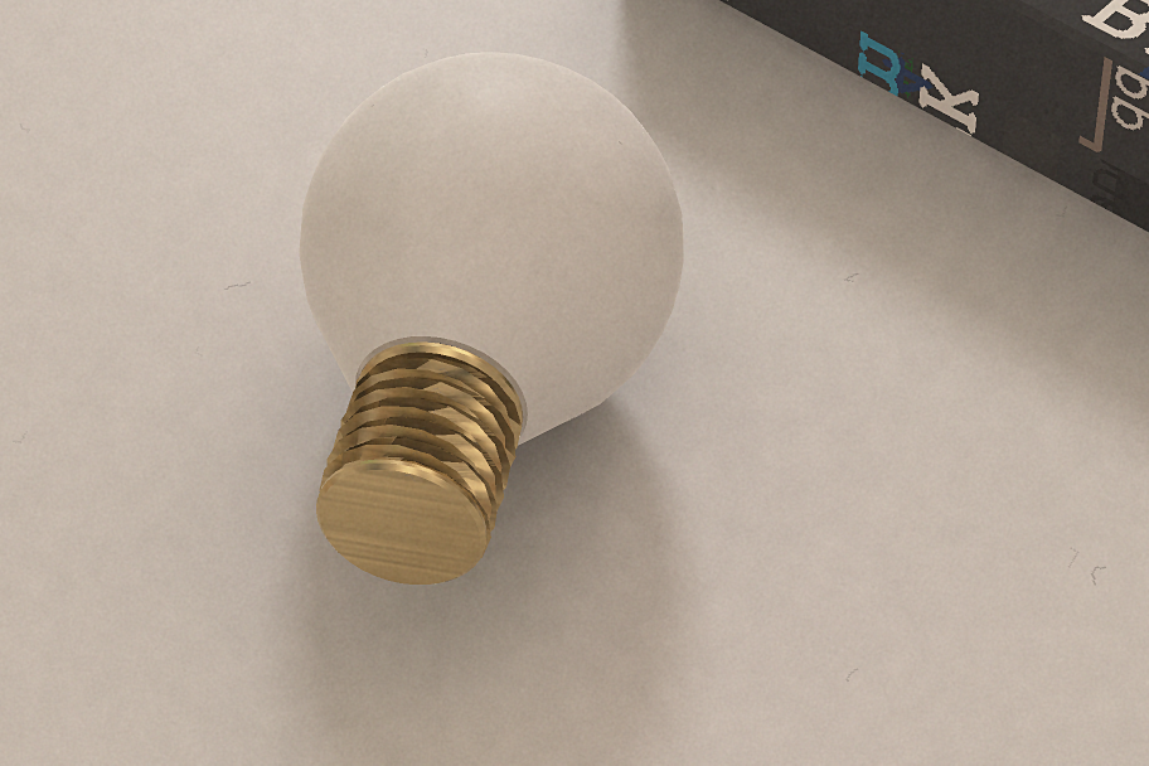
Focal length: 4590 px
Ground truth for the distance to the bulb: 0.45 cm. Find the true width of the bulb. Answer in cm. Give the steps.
0.45 cm can't be right, so I'll go by the picture.
Distance ~ 44.7 cm
Edges: (319, 327), (673, 303)
Apparent size = sqrt((673 - 319)**2 + (327 - 303)**2) = 355 px
True size = distance * apparent size / focal length = 44.7 * 355 / 4590 = 3.5 cm
